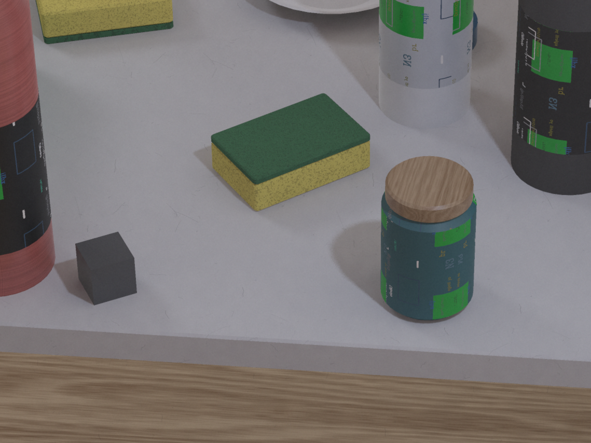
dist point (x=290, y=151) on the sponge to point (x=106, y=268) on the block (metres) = 0.2
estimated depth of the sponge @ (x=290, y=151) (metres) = 1.89
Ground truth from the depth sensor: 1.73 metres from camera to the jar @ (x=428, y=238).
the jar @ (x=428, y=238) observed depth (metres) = 1.73
